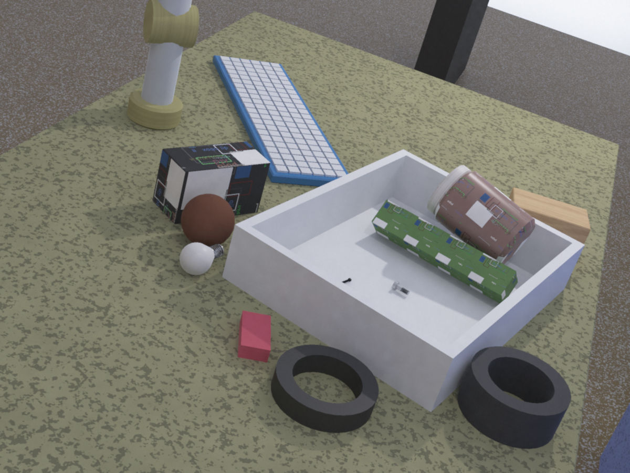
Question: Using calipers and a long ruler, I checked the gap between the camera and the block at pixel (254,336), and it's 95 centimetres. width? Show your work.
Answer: Distance from the camera ≈ 95.0 cm (as stated)
Edges: (239, 335), (270, 337)
Size in the image = sqrt((270 - 239)^2 + (337 - 335)^2) = 31 px
Focal length ≈ 960 px
Actual size = distance from the camera * size in the image / focal length = 95.0 * 31 / 960 = 3.1 cm
